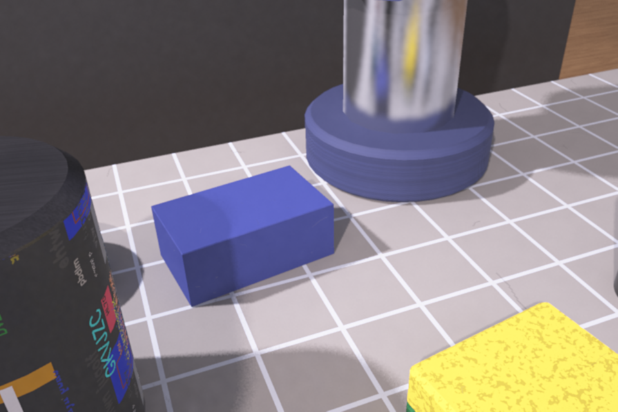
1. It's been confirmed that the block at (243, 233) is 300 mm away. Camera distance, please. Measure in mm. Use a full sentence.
The z-distance from the camera to the block at (243, 233) is 300 mm.
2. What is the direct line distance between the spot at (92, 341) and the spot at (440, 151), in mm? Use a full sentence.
Going straight from the spot at (92, 341) to the spot at (440, 151) covers 240 mm.
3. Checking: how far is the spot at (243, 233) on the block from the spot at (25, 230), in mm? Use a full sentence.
The Euclidean distance from the spot at (243, 233) on the block to the spot at (25, 230) measures 144 mm.
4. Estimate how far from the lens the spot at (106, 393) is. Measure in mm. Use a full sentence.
Seen from the camera, the spot at (106, 393) lies at a depth of 207 mm.
